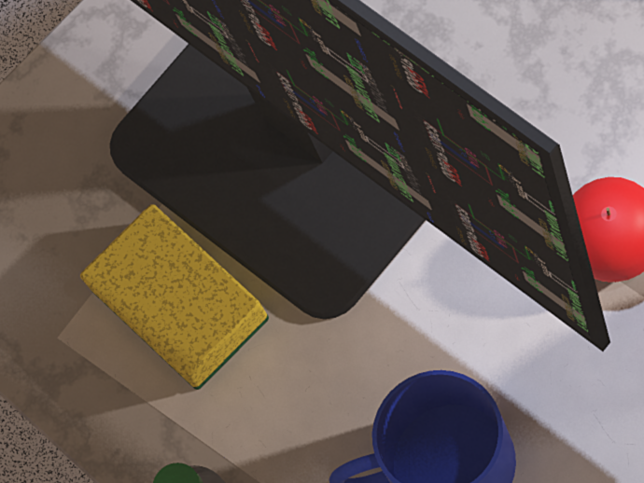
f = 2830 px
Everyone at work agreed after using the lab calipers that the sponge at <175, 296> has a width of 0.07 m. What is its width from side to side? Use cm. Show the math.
True size ≈ 7.0 cm, as given
There's nothing to calculate: the width is 7.0 cm.
